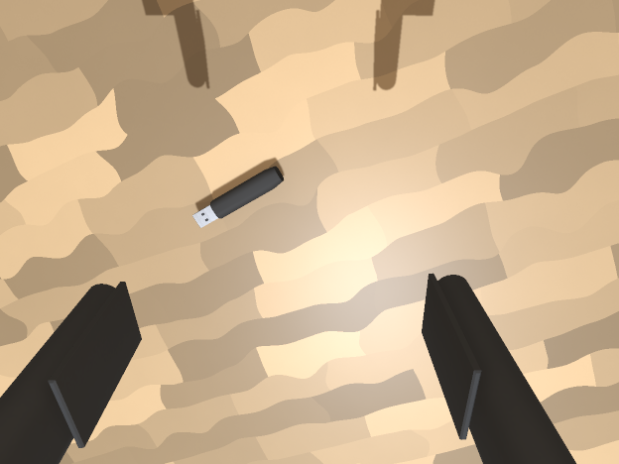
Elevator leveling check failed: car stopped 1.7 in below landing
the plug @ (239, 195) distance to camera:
8.2 in.
